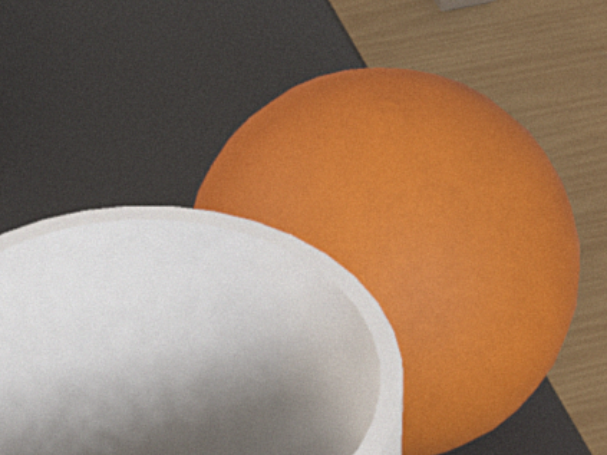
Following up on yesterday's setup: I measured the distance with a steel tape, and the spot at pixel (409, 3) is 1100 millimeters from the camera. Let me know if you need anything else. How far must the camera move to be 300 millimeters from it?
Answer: 800 millimeters
